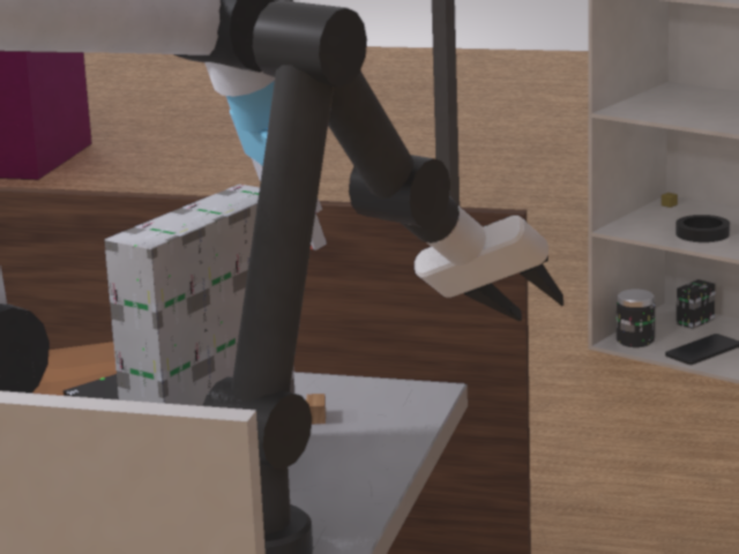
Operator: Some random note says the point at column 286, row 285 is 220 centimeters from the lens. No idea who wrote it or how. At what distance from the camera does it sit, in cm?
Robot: 167 centimetres
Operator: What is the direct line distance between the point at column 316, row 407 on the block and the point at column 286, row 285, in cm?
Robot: 38 centimetres
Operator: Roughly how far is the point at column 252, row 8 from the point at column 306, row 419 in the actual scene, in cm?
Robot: 44 centimetres
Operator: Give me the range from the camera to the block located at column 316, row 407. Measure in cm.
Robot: 202 centimetres
